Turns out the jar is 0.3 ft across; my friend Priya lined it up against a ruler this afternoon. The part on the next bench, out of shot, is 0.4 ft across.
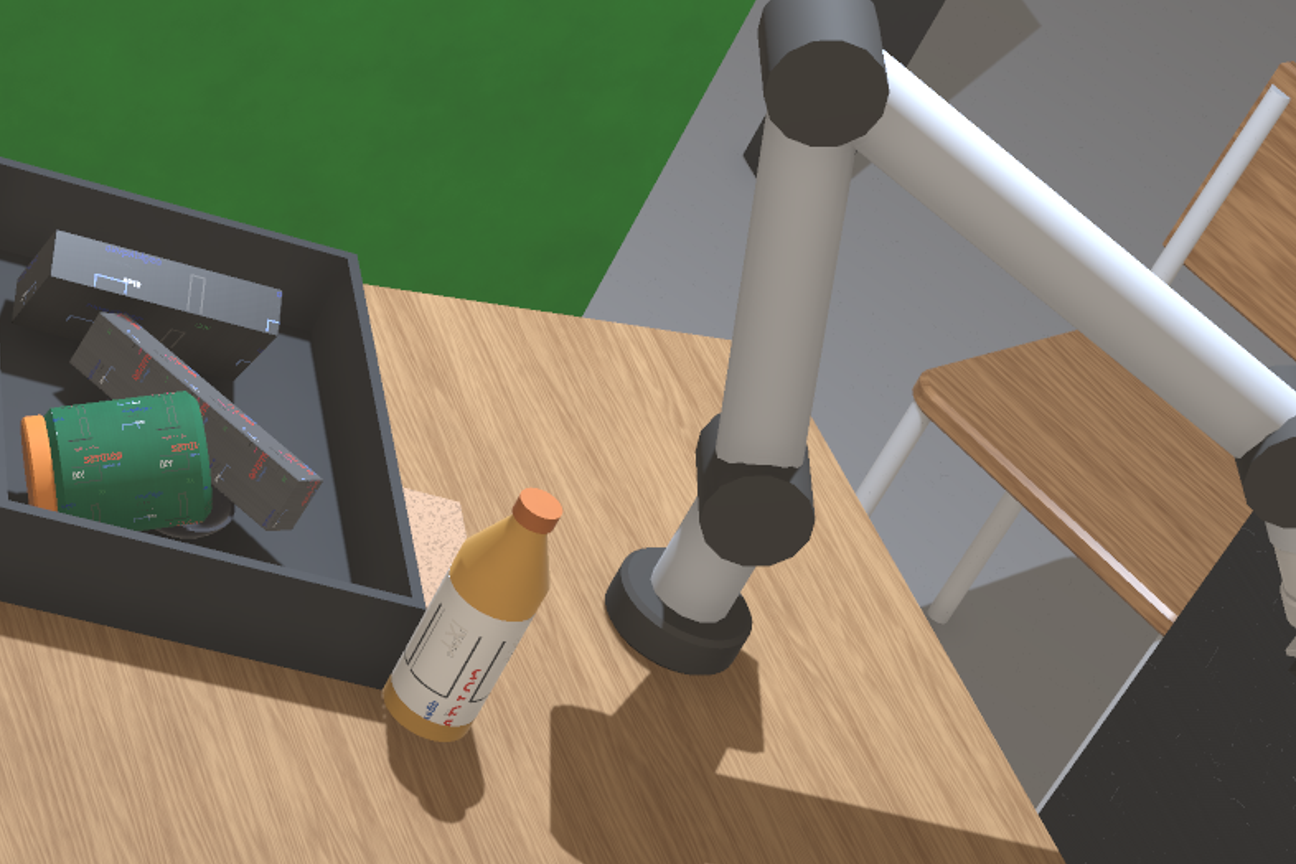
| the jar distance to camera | 8.4 ft |
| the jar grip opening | 0.3 ft |
